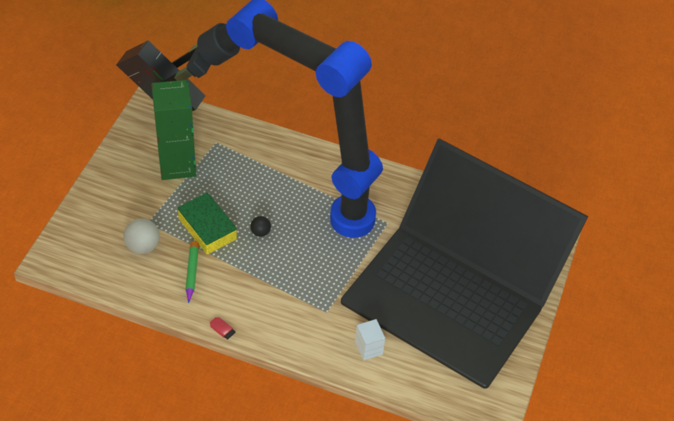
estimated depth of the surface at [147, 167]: 2.37 metres
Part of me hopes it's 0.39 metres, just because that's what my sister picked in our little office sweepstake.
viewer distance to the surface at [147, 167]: 2.37 metres
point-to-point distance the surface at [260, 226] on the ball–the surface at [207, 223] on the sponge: 0.1 metres
